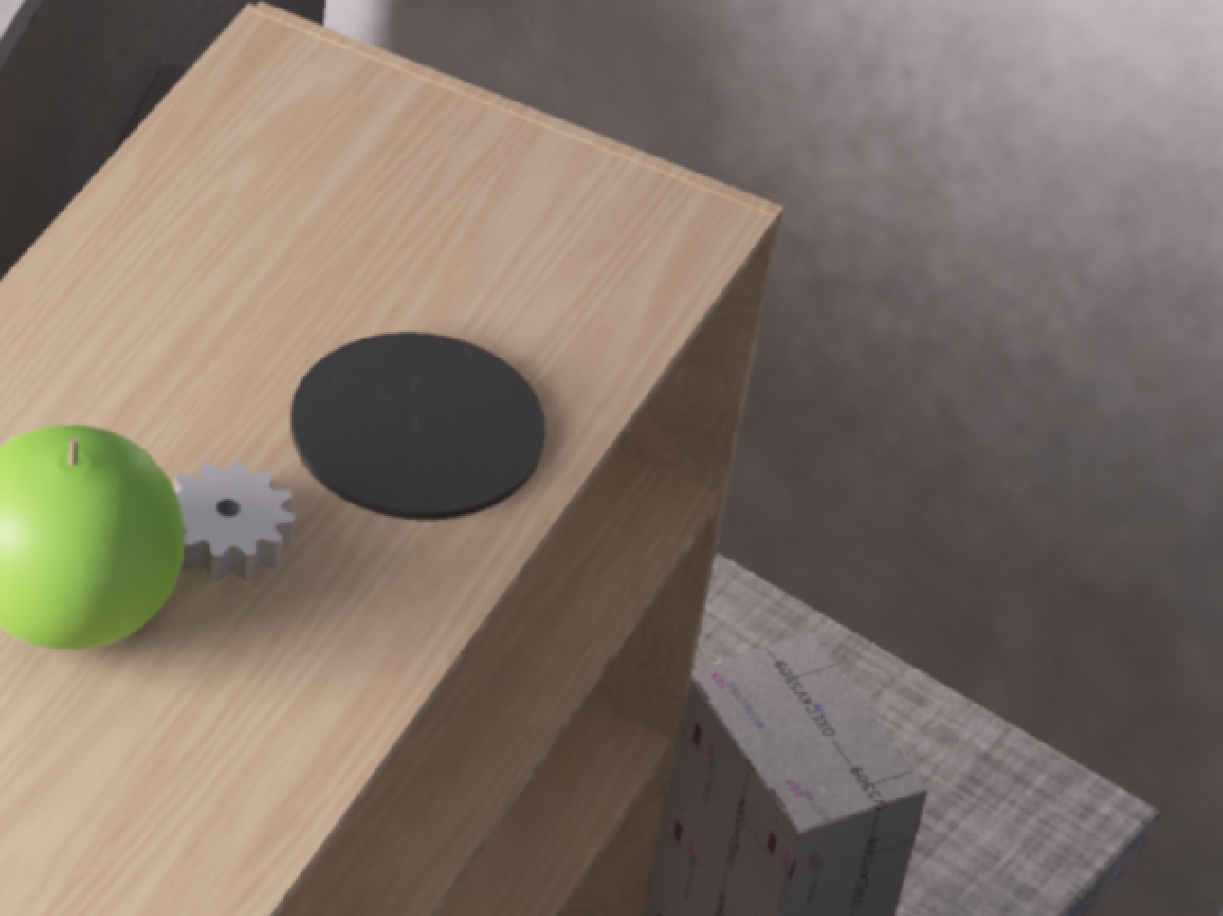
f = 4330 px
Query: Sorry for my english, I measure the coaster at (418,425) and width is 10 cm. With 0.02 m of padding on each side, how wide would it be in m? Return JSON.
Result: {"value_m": 0.14}
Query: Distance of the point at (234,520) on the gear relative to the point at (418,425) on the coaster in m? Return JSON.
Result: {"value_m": 0.1}
